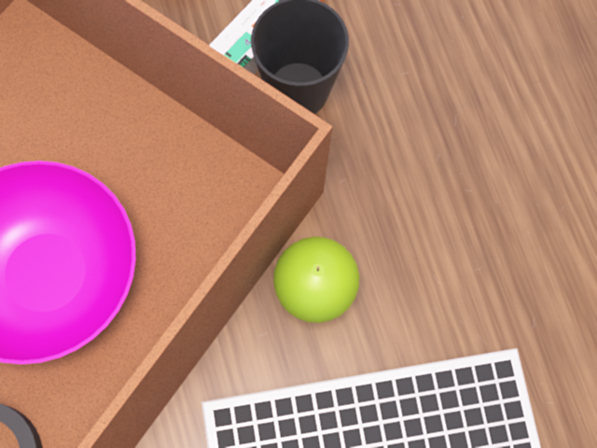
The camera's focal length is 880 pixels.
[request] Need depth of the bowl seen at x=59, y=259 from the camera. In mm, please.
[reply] 859 millimetres
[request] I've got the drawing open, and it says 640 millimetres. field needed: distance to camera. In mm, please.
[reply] 640 millimetres
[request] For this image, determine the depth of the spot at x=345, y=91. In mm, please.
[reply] 688 millimetres
